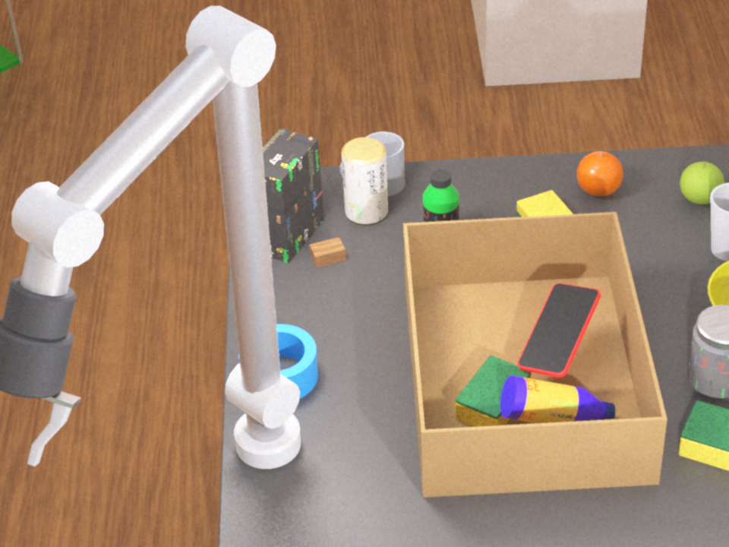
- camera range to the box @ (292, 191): 2.32 m.
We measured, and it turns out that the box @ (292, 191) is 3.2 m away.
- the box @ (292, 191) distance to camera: 3.2 m.
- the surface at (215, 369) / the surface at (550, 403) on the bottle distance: 1.66 m.
